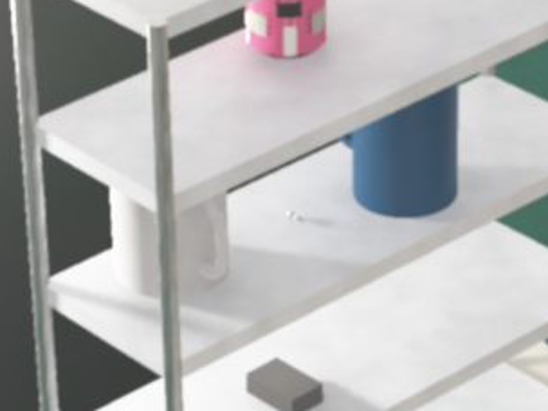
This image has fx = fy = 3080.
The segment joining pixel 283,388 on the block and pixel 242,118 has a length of 0.3 m.
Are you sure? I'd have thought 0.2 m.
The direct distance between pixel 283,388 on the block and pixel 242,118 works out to 0.3 m.
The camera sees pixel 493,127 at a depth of 2.6 m.
